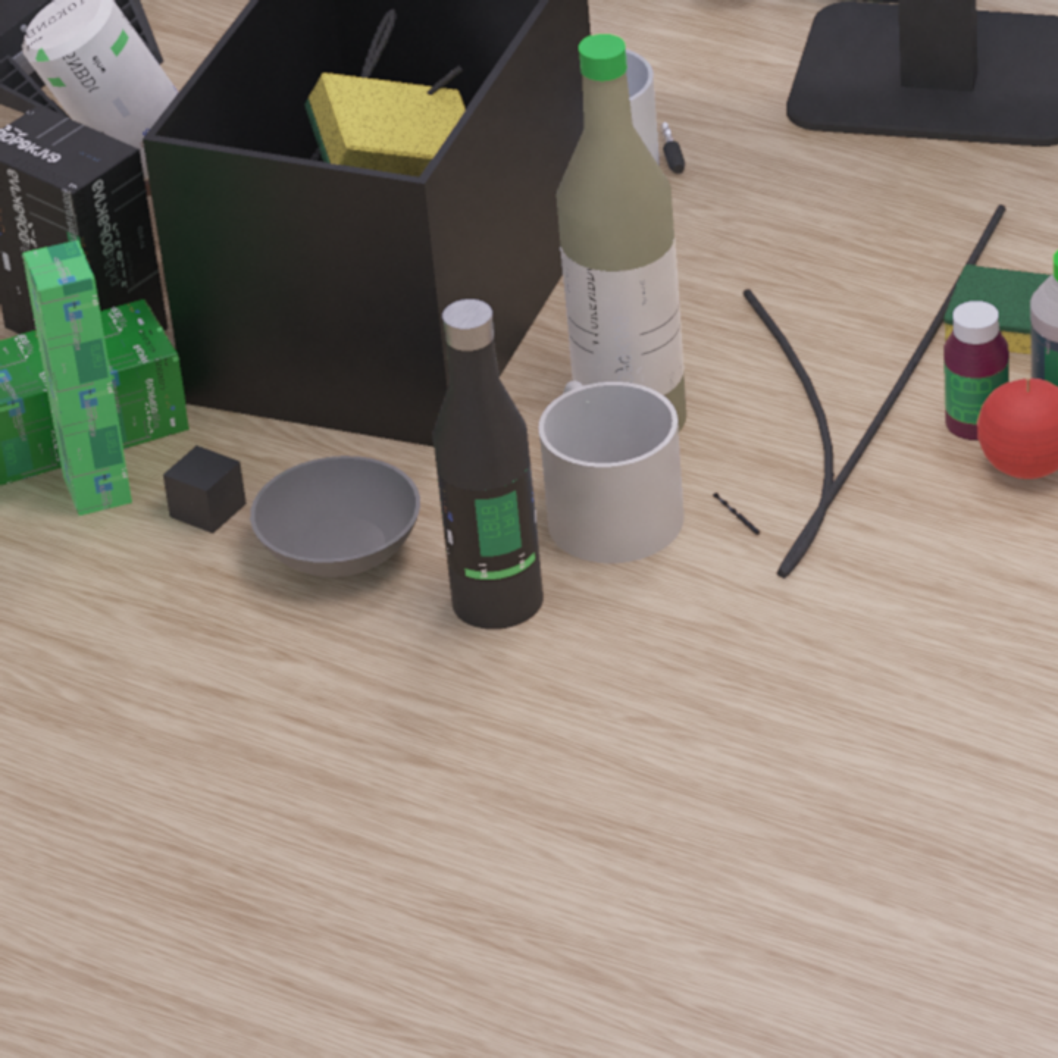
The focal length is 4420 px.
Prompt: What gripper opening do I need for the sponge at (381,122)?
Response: I'd estimate 0.09 m.

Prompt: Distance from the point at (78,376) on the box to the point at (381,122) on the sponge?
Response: approx 0.28 m

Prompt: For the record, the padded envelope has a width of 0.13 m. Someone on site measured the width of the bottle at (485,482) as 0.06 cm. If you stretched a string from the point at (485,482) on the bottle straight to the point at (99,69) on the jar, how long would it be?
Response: They're about 0.54 m apart.

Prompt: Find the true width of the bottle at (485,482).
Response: That 0.06 cm doesn't fit this picture. I'd estimate 0.06 m.

